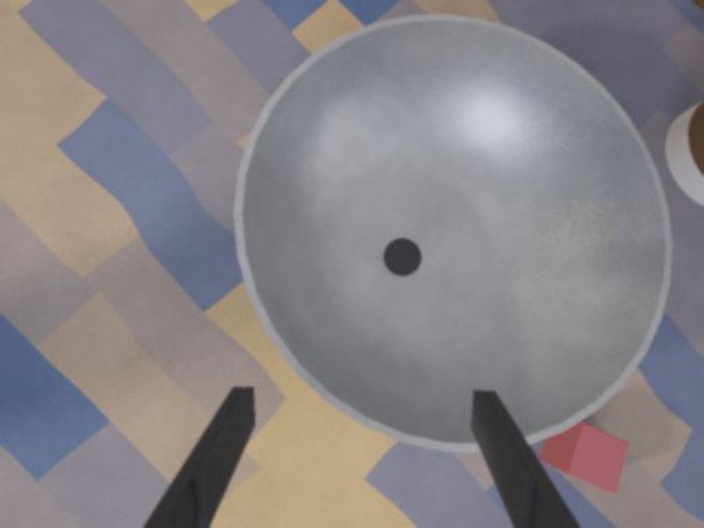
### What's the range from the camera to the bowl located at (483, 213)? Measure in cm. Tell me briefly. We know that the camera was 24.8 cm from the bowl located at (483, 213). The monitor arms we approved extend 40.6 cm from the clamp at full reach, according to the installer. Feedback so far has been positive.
The camera is separated from the bowl located at (483, 213) by 24.8 cm.

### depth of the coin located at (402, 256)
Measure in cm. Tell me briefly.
The range from the camera to the coin located at (402, 256) is 23.5 cm.

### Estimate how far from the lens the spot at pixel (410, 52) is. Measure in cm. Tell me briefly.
The distance between the lens and the spot at pixel (410, 52) is 21.1 cm.

